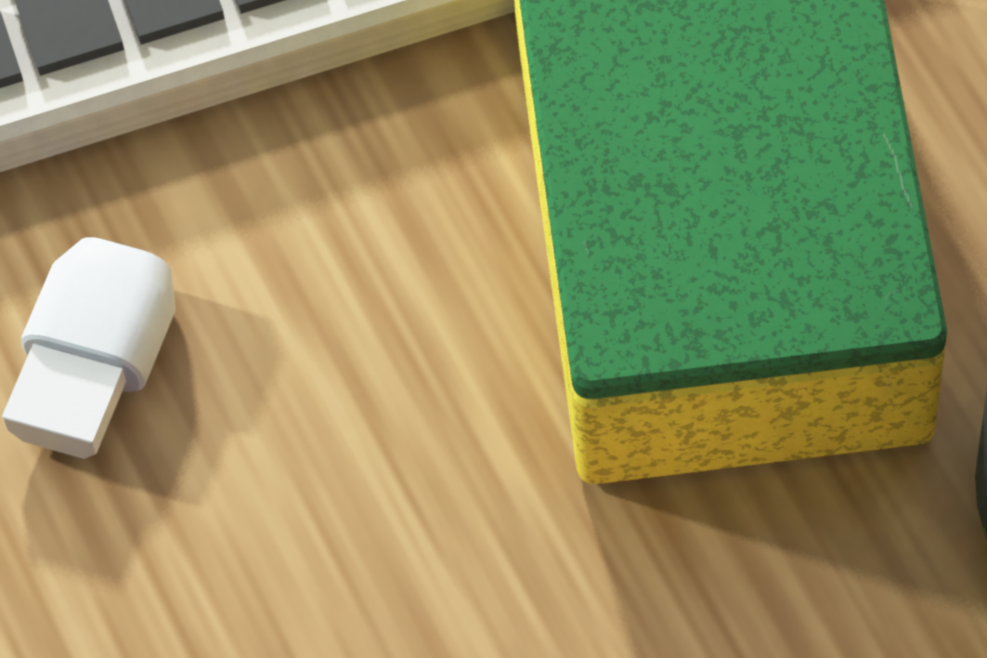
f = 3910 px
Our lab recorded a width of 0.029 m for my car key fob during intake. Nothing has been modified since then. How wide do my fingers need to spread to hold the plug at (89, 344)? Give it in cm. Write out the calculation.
Distance ≈ 68.3 cm
Opposite edges: (28, 323), (148, 372)
Size in the image = sqrt((148 - 28)^2 + (372 - 323)^2) = 130 px
Real size = distance * size in the image / focal length = 68.3 * 130 / 3910 = 2.3 cm
